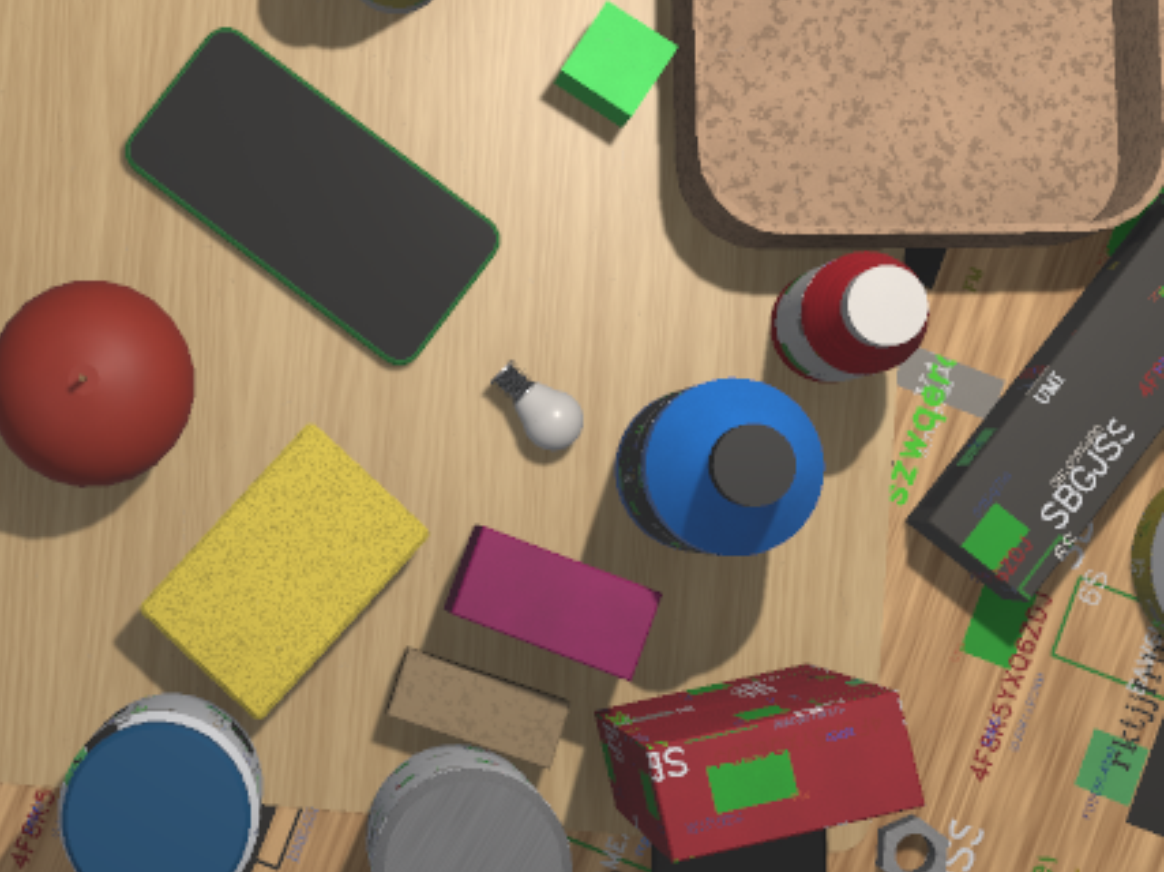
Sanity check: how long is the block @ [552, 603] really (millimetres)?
78 mm

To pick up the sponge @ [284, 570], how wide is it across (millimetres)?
66 mm

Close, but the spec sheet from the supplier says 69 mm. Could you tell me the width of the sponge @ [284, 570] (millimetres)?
69 mm

